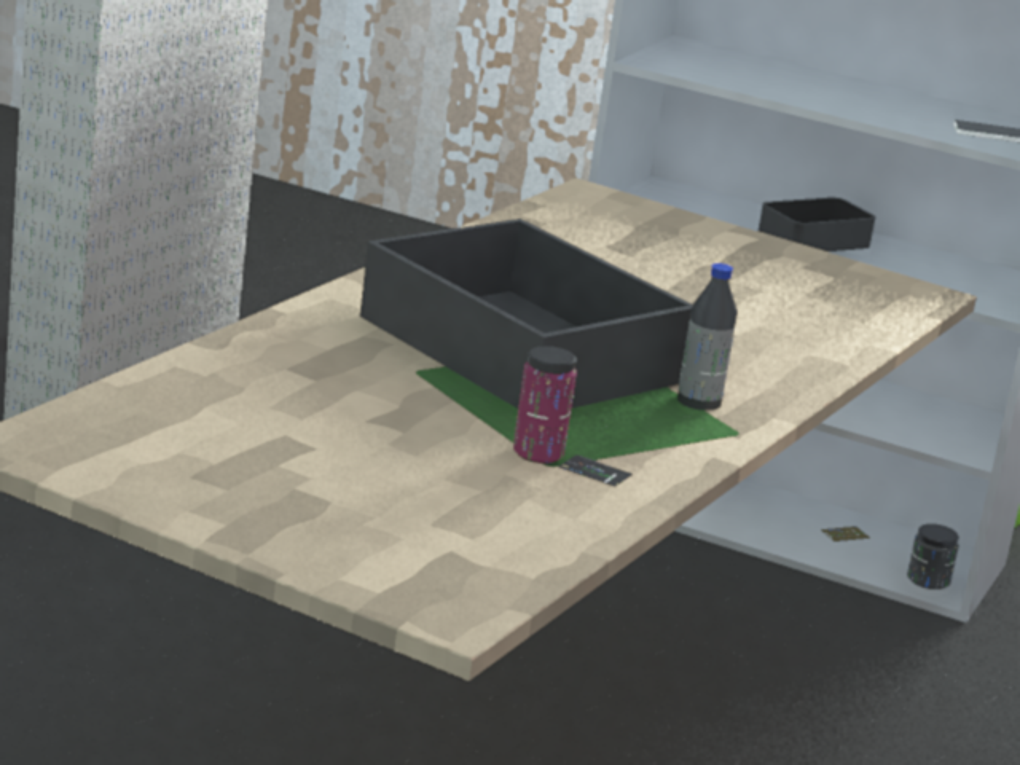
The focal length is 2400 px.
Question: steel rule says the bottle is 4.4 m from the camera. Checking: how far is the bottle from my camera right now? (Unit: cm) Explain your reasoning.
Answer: Distance from the camera = 440.0 cm (given)
So the depth is 440.0 cm.
